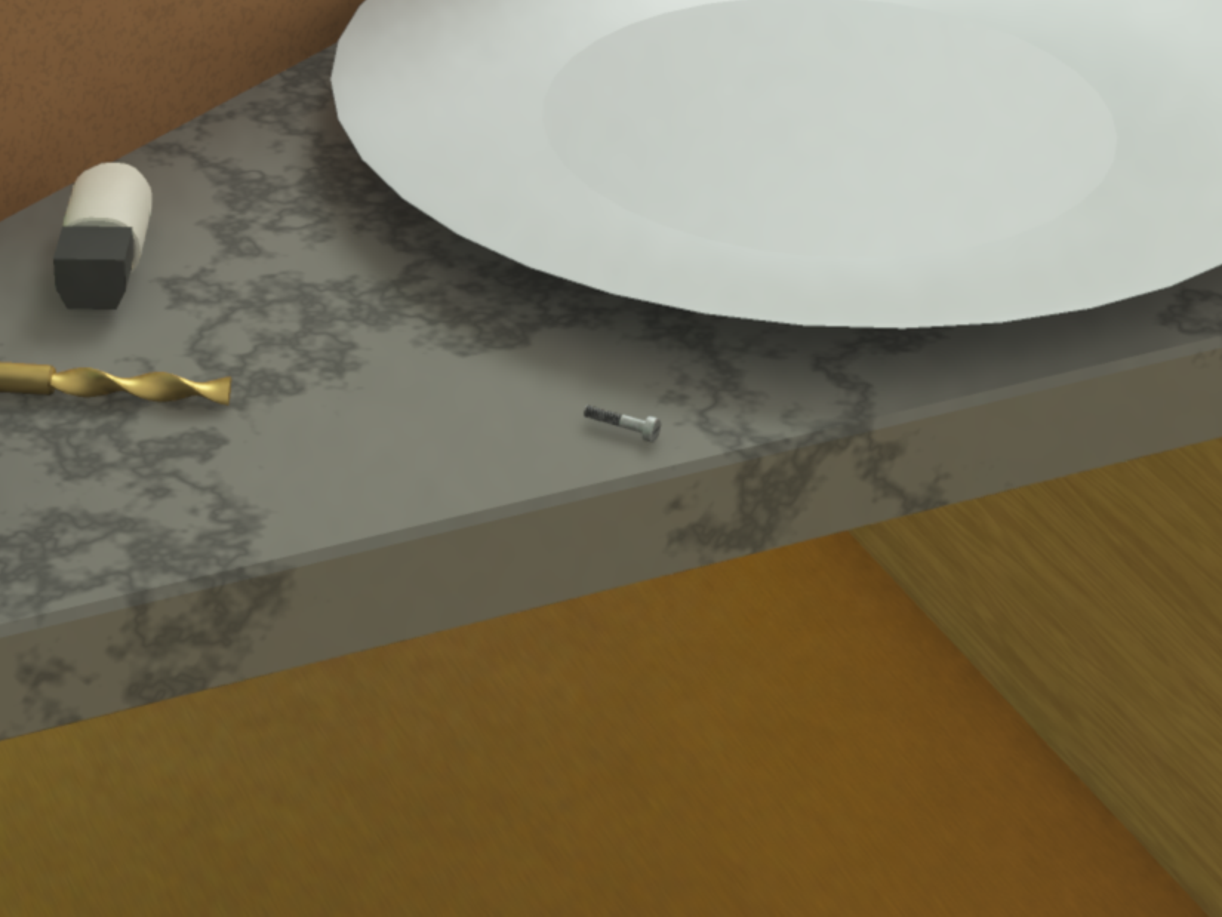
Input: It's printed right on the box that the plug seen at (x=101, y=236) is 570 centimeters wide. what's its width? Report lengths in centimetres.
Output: It looks closer to 2 centimeters, so I'd double-check that 570 centimeters.
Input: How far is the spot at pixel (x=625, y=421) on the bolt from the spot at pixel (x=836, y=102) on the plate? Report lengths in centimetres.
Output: 17.3 centimeters
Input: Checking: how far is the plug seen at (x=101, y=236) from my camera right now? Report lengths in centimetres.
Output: 81.4 centimeters
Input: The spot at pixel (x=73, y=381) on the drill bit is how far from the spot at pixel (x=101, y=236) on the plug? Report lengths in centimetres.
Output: 5 centimeters
